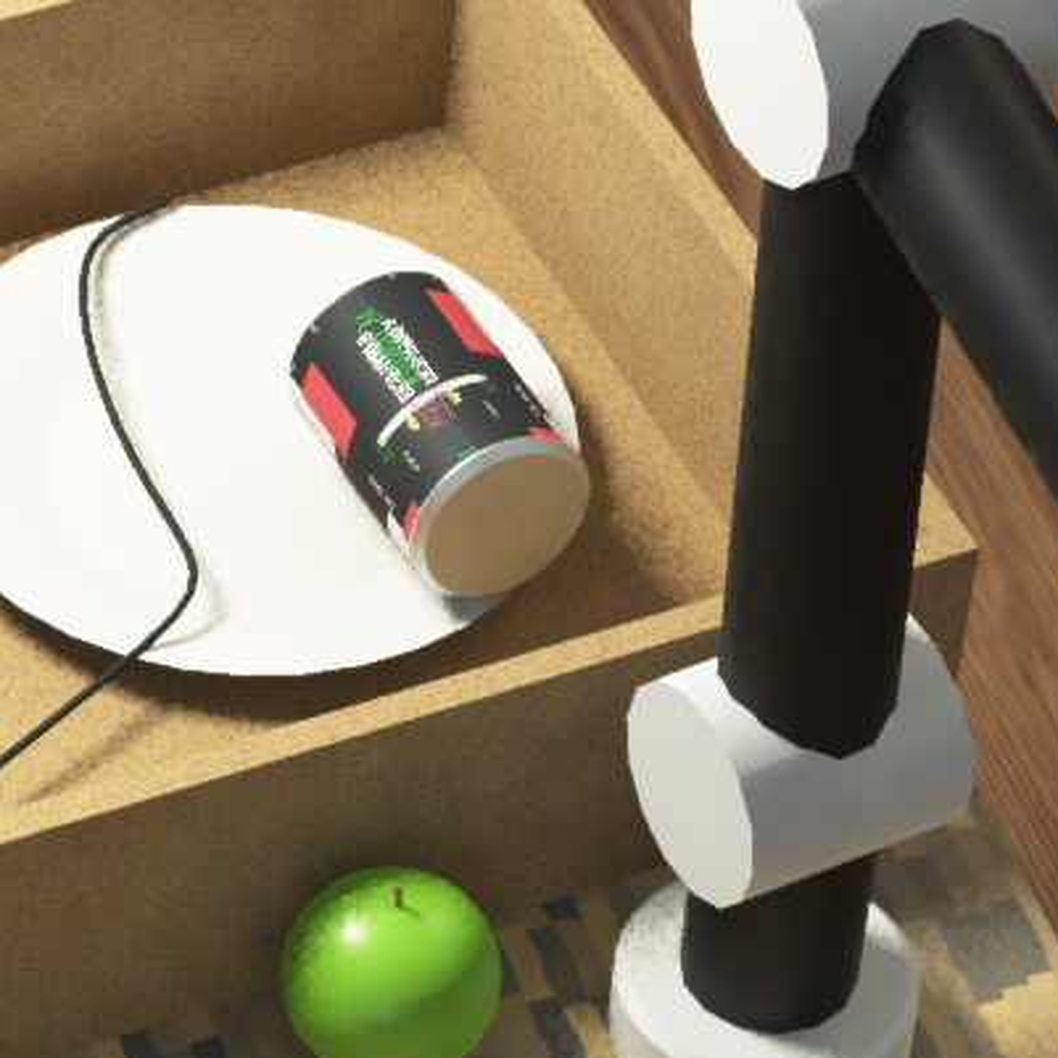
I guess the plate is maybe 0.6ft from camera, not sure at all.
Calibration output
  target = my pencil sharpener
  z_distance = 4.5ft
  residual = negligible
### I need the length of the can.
Roughly 0.4ft

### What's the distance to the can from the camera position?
Roughly 10.5ft

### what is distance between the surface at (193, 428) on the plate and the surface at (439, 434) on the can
Roughly 0.5ft

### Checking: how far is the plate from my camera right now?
Roughly 10.9ft

